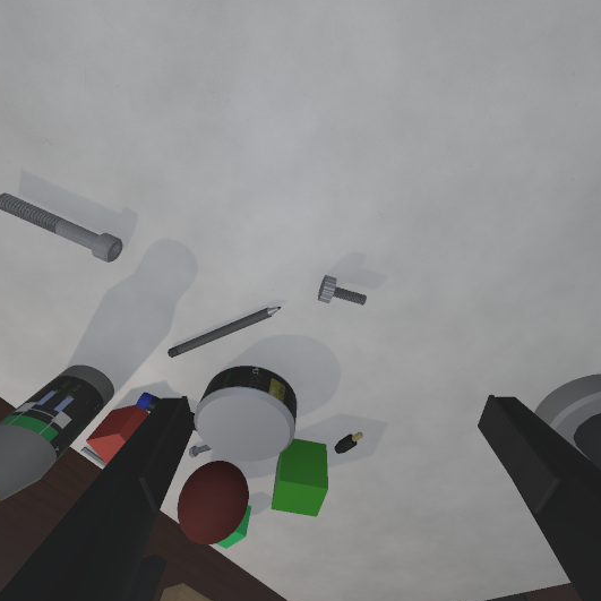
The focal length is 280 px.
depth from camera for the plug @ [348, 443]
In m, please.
0.267
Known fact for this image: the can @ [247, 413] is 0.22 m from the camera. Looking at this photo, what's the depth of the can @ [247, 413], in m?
0.22
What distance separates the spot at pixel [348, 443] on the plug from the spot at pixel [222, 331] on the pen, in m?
0.161
